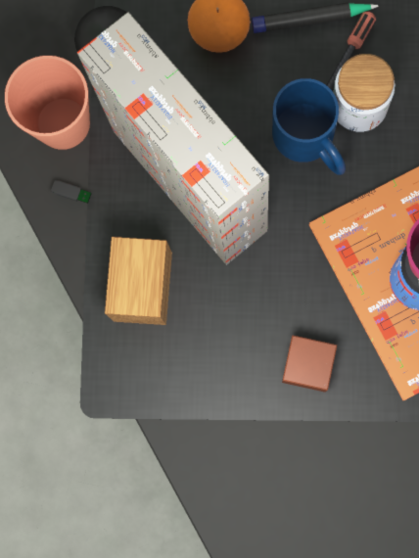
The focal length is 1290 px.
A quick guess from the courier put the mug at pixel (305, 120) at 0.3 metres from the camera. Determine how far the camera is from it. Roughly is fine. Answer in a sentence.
The camera is 1.4 metres from the mug at pixel (305, 120).

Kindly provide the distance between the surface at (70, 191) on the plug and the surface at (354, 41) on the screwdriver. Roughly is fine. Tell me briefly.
roughly 0.4 metres

